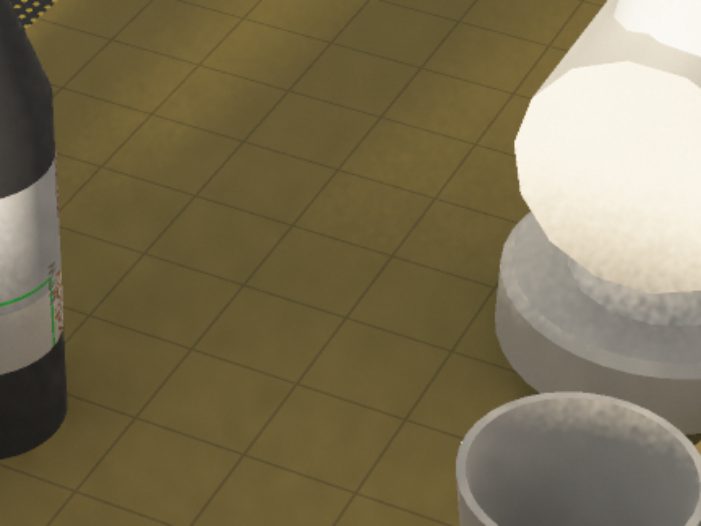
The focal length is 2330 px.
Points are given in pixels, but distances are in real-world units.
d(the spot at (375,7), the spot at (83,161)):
18.3 cm
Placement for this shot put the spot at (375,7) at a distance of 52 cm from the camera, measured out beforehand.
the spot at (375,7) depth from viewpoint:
52 cm
